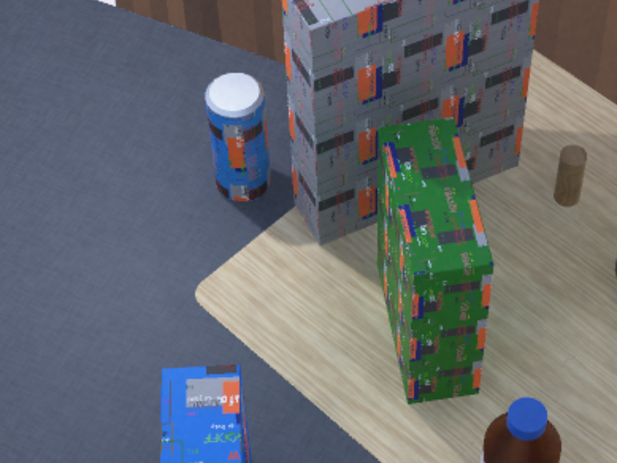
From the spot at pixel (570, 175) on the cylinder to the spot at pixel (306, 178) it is 0.8 feet.
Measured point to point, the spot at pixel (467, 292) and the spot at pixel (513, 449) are 0.4 feet apart.
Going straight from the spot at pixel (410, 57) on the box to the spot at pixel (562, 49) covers 1.8 feet.
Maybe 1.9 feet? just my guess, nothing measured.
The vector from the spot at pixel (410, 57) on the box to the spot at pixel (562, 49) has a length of 1.8 feet.
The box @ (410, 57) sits 4.3 feet from the camera.
